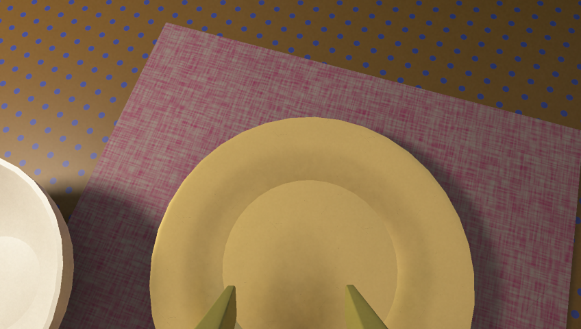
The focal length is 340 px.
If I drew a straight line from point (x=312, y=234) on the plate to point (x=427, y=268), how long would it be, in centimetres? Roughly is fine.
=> roughly 8 centimeters
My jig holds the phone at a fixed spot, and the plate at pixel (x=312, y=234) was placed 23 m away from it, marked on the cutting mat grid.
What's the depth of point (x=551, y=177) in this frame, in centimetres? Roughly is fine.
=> roughly 24 centimeters
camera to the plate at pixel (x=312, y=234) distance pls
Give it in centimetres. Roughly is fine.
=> That 23 m doesn't fit this picture. I'd estimate 23 centimeters.
